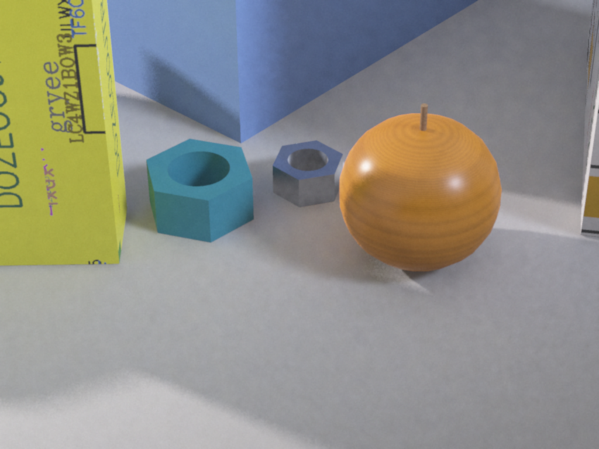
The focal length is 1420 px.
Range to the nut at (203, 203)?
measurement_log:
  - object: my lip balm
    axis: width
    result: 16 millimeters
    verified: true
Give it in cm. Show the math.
Real size ≈ 4.0 cm
Opposite edges: (149, 194), (252, 186)
Apparent size = √((252 - 149)² + (194 - 186)²) = 103 px
Depth = focal length · real size / apparent size = 1420 · 4.0 / 103 = 55.1 cm
